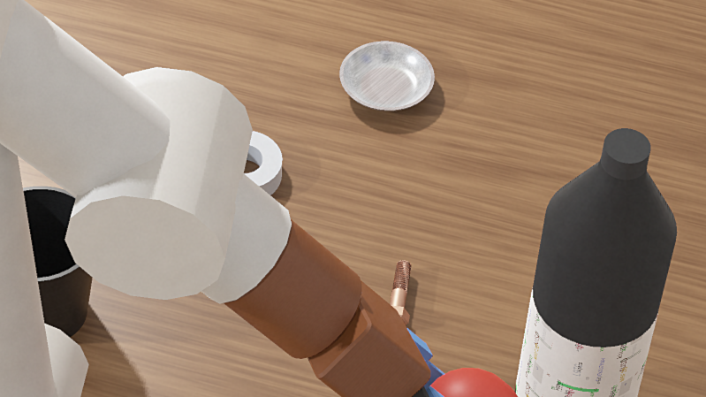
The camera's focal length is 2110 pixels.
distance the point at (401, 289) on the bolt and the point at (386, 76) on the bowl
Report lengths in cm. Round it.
24 centimetres
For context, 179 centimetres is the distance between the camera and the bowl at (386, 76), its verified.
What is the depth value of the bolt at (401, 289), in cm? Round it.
Depth: 163 centimetres.
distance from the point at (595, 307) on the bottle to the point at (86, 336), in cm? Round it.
I get 42 centimetres.
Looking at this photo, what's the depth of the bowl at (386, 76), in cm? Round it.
The camera is 179 centimetres from the bowl at (386, 76).
